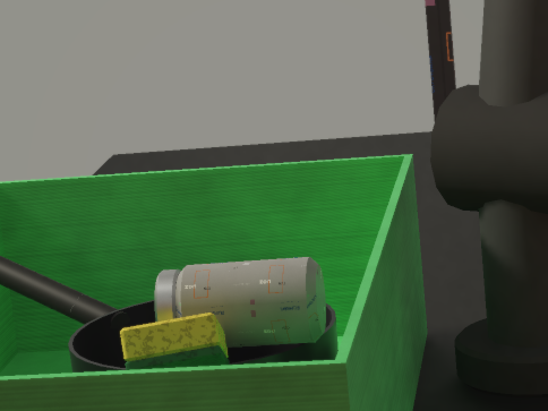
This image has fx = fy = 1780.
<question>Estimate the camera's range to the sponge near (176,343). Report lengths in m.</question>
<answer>1.138 metres.</answer>
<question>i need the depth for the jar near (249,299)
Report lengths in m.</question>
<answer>1.239 metres.</answer>
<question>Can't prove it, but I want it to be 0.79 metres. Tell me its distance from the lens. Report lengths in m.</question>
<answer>1.239 metres.</answer>
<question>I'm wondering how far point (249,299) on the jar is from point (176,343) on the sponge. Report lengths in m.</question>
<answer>0.113 metres.</answer>
